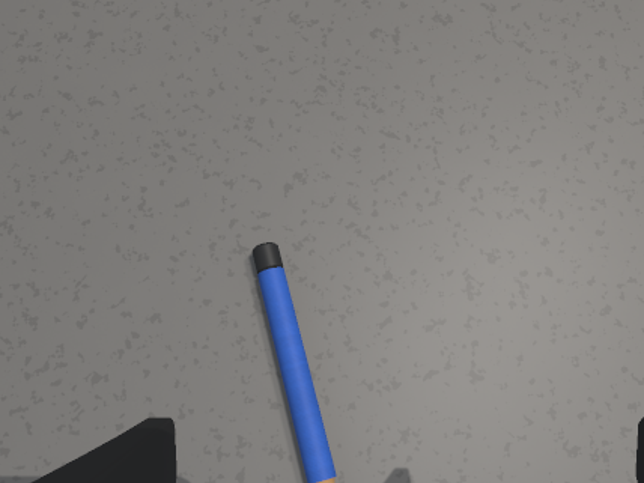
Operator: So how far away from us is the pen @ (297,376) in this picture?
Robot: 218 millimeters.
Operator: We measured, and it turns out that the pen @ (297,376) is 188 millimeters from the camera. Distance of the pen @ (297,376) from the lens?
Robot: 188 millimeters.
